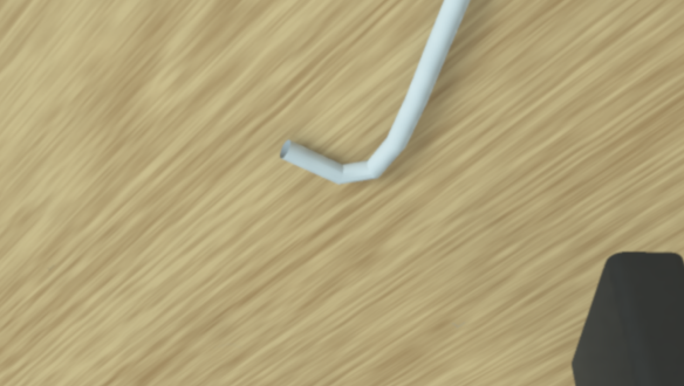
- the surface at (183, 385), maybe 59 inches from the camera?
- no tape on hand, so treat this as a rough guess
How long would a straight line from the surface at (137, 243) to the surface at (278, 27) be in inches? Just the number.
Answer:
2.8
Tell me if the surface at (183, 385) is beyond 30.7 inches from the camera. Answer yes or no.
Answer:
No
